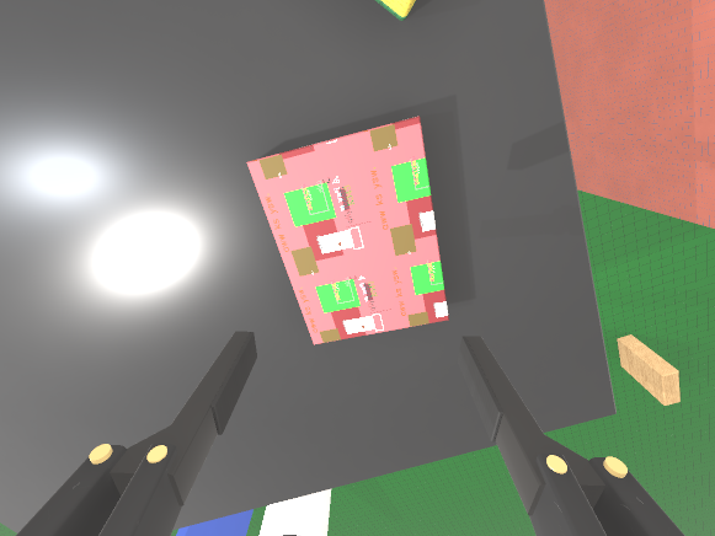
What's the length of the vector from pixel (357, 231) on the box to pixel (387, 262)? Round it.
My estimate is 3 centimetres.

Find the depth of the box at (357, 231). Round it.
The camera is 22 centimetres from the box at (357, 231).

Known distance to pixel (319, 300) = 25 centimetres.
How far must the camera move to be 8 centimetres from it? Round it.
It works out to 17 centimetres.

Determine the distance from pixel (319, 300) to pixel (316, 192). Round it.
9 centimetres

